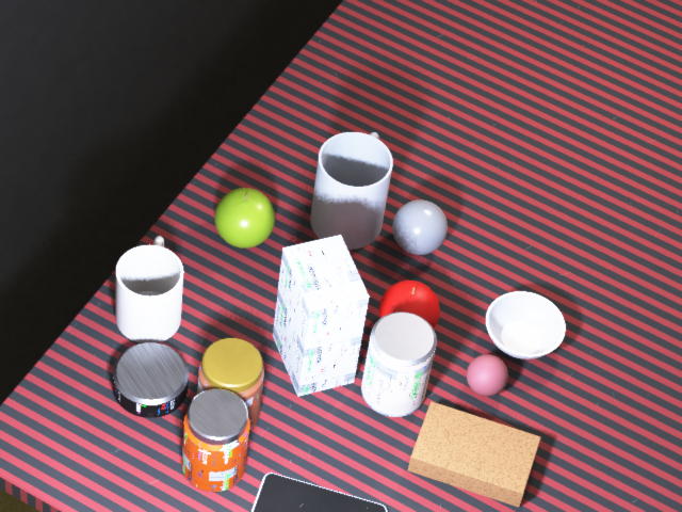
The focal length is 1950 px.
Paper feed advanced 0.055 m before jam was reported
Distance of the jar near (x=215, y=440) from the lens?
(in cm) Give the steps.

True size ≈ 7.0 cm
Edge pixels: (183, 436), (248, 443)
Apparent size = sqrt((248 - 183)^2 + (443 - 436)^2) = 65 px
Depth = focal length * true size / apparent size = 1950 * 7.0 / 65 = 210.0 cm
